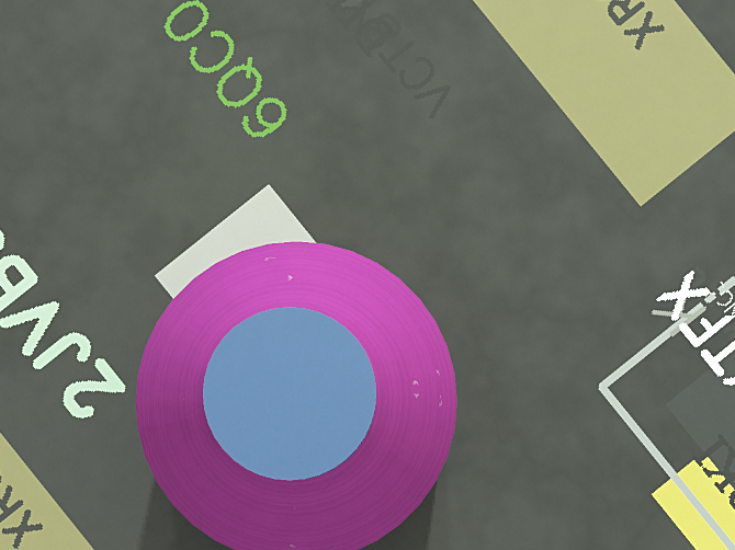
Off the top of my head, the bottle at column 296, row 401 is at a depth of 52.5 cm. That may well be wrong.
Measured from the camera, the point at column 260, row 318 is 55.1 cm away.
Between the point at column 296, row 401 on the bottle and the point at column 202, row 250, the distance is 16.3 cm.
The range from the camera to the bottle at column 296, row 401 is 55 cm.
